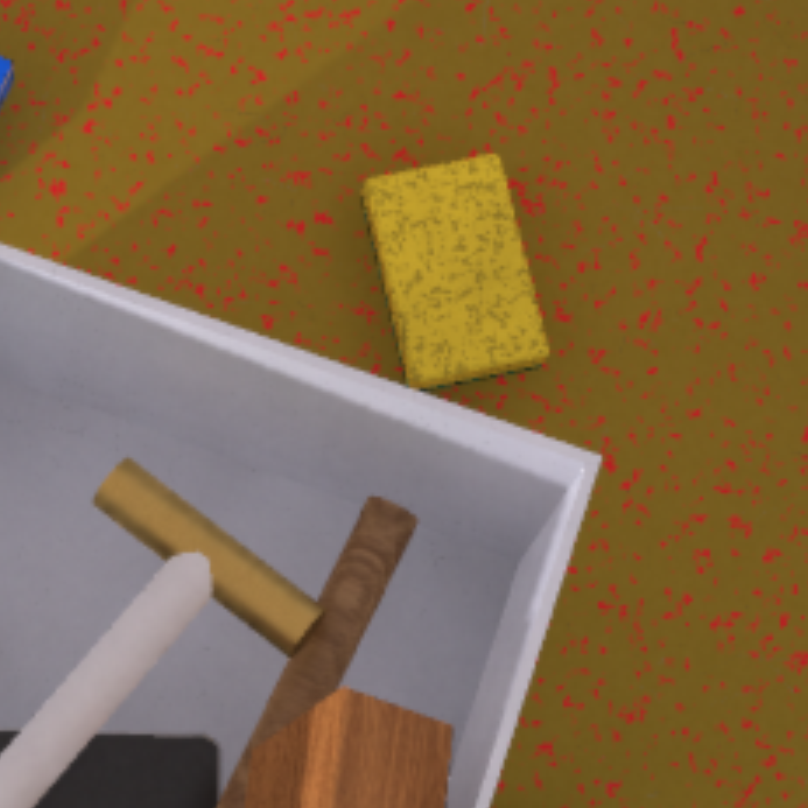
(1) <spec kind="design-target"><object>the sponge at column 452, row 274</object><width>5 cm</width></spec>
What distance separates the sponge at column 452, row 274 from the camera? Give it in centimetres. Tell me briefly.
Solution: 164 cm.
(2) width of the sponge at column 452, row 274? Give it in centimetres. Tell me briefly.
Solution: My estimate is 7 cm.
